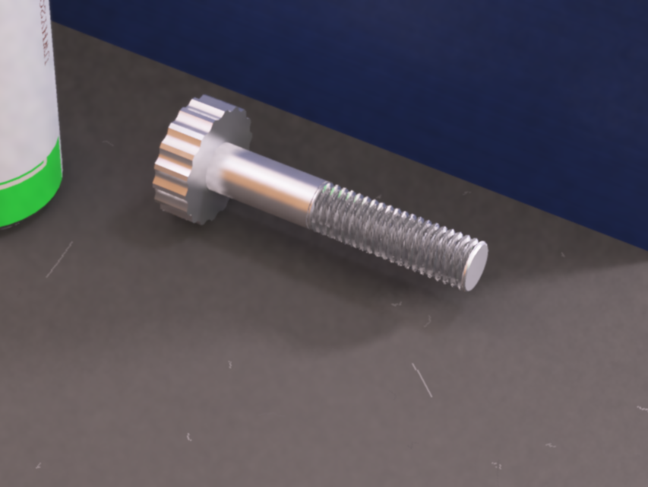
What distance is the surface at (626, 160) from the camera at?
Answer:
59.2 cm.
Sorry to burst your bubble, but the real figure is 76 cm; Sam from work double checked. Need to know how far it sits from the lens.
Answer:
76 cm.
